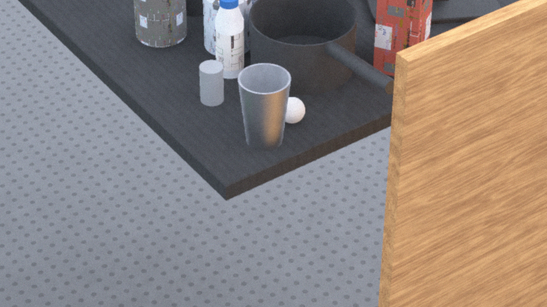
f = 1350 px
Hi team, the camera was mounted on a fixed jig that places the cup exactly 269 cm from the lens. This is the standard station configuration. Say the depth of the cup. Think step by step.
Depth = 269.0 cm (from the question)
So the depth is 269.0 cm.
